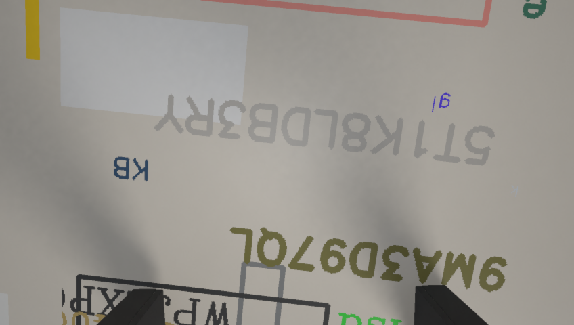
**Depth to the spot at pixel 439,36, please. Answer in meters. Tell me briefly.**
The spot at pixel 439,36 sits about 0.084 metres away.

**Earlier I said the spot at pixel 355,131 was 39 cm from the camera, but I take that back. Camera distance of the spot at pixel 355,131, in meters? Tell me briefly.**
It's about 0.088 metres away.

